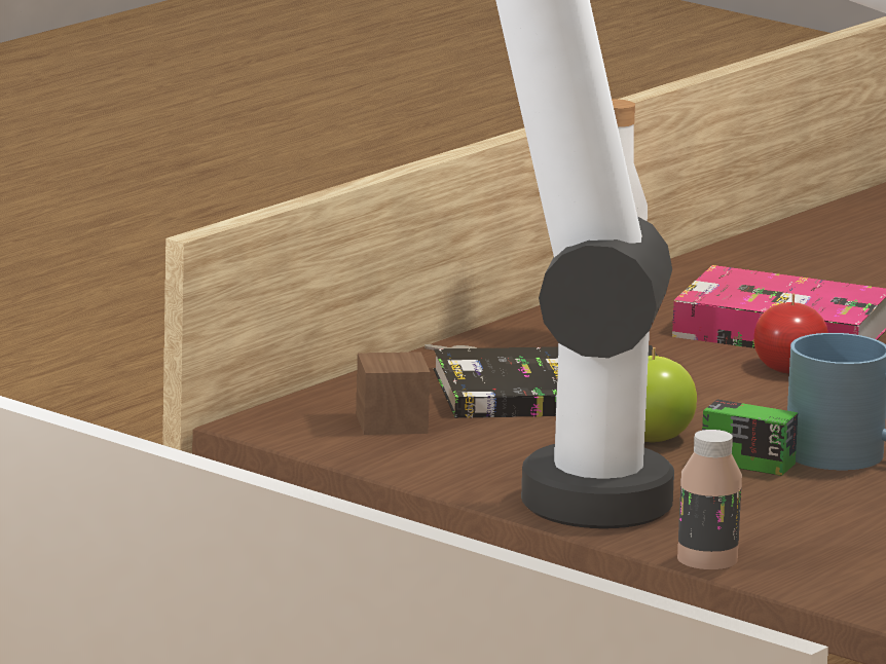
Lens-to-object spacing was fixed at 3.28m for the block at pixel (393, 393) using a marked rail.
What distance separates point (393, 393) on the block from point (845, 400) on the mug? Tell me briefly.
Straight line: 0.3m.
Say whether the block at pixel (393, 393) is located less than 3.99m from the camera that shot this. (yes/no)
Yes.
